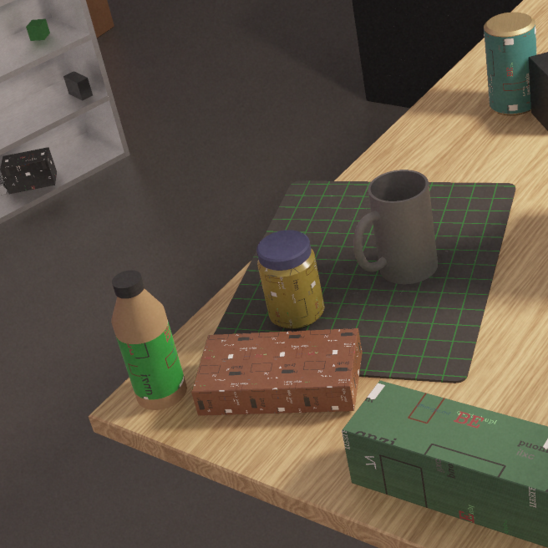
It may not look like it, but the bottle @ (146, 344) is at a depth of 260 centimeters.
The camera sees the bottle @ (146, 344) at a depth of 260 centimeters.
